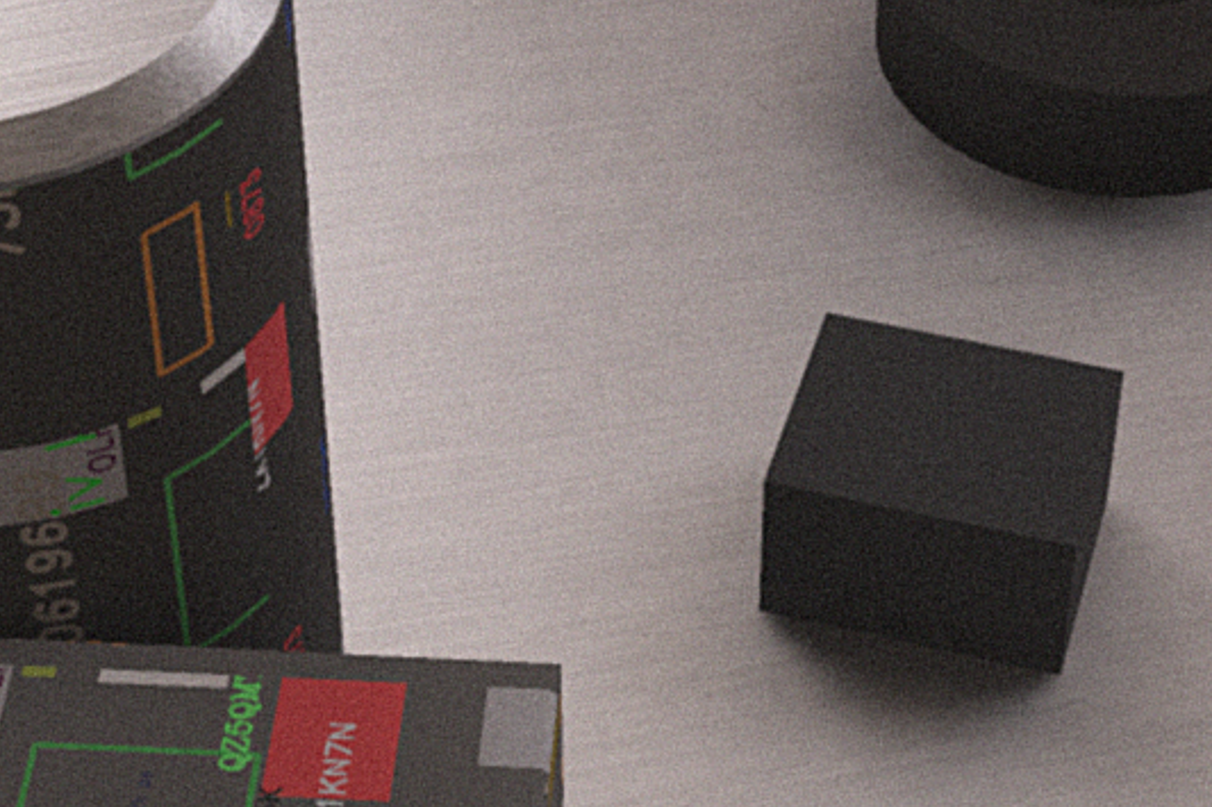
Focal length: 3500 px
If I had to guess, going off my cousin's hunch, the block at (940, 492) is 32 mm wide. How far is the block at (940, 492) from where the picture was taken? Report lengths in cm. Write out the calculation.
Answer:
Real span ≈ 4.1 cm
Edges: (774, 455), (1099, 525)
Span in the image = √((1099 - 774)² + (525 - 455)²) = 332 px
Distance = focal length × real span / span in the image = 3500 × 4.1 / 332 = 43.2 cm
